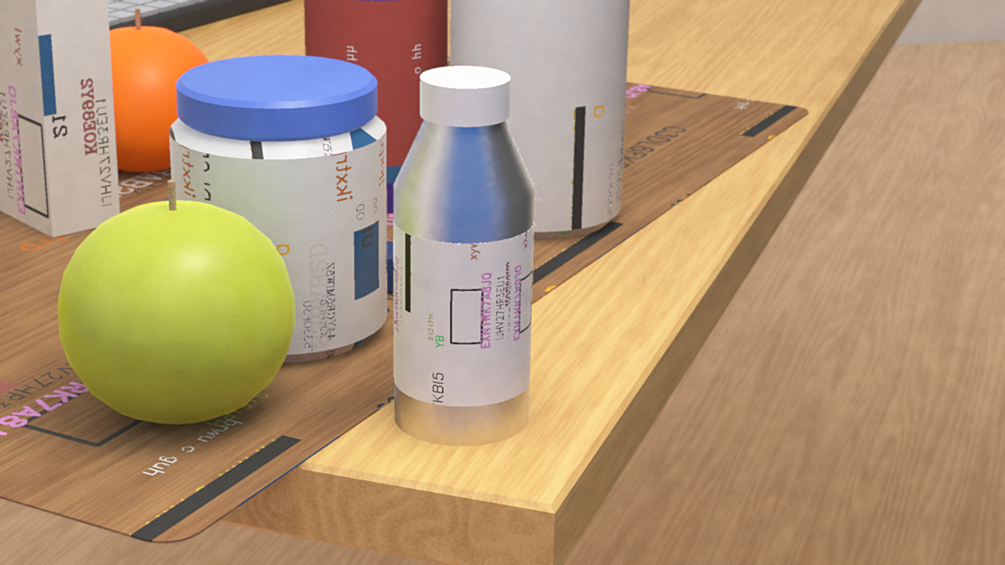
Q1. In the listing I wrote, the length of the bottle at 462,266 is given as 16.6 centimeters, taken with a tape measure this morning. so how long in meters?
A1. 0.166 m

